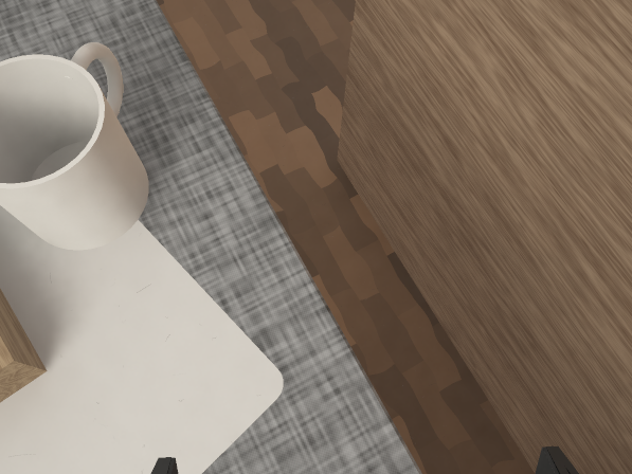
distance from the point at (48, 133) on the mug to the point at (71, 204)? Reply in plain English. I get 3.6 in.
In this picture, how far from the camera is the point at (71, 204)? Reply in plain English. It's roughly 12.1 in from the lens.
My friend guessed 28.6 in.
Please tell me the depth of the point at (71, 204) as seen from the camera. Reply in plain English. Roughly 12.1 in.
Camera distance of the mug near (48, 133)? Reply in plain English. It's about 14.5 in away.
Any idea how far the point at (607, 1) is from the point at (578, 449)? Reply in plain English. Close to 25.3 in.
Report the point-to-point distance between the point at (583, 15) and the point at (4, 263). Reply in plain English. Around 18.7 in.
